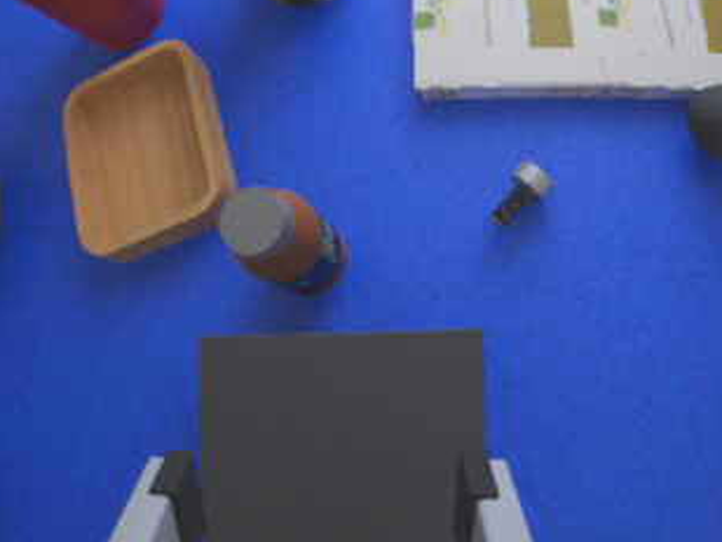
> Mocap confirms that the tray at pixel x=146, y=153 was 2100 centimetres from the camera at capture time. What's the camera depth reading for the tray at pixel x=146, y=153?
That 2100 centimetres doesn't fit this picture. I'd estimate 37.6 centimetres.
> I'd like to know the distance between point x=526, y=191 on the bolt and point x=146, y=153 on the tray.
23.7 centimetres
